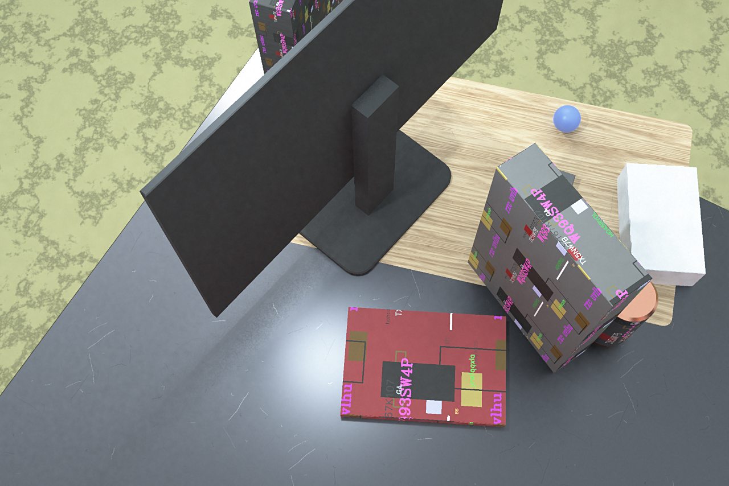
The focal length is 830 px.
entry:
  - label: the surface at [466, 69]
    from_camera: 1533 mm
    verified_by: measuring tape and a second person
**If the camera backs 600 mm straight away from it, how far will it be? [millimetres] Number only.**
2133

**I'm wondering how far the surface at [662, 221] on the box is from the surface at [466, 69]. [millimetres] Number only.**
778

